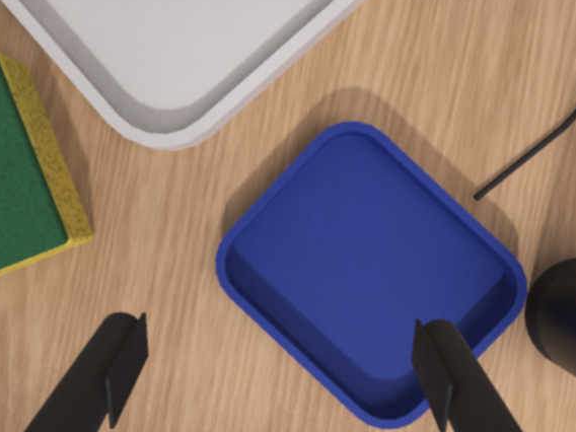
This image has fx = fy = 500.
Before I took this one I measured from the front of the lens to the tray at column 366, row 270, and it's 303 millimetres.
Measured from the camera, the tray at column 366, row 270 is 303 millimetres away.
